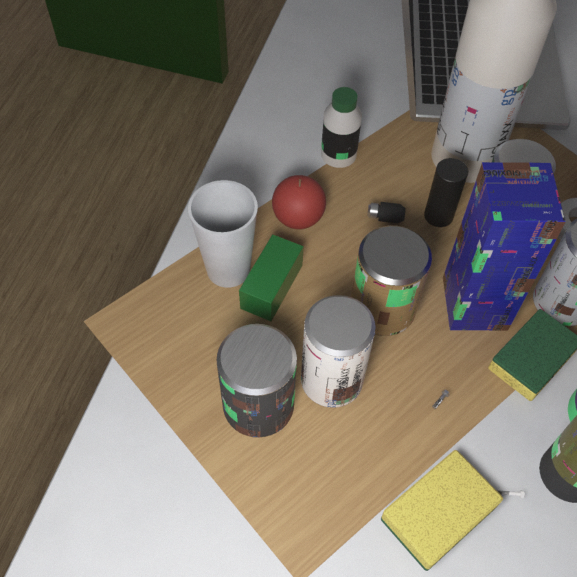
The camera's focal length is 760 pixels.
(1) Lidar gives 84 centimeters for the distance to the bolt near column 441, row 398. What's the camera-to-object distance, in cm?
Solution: 84
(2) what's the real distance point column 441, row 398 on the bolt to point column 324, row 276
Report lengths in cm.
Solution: 20.8
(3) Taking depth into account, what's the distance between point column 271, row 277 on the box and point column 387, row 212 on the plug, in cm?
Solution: 18.6
